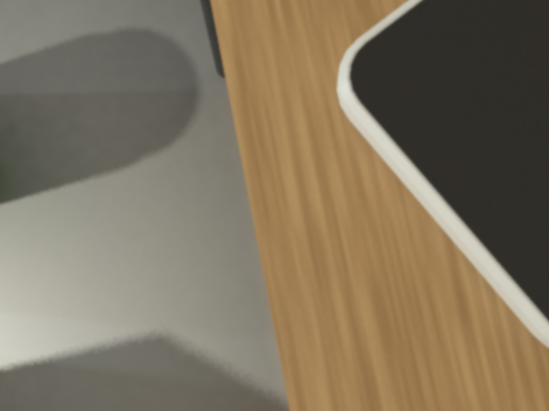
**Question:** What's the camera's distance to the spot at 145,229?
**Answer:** It's 16.9 in away.

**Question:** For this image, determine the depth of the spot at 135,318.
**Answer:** Around 16.5 in.

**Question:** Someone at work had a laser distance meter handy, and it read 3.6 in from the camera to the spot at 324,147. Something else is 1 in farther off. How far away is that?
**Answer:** Going by the figure you gave, it's 4.6 in.

